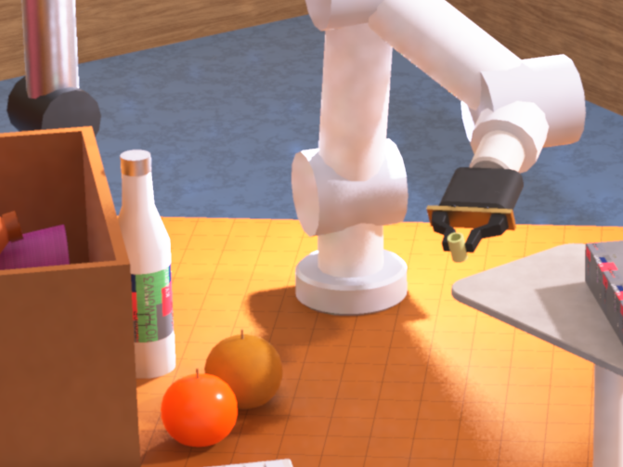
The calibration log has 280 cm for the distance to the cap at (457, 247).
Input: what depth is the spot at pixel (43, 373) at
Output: approx. 270 cm
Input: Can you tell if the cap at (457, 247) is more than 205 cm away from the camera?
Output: yes
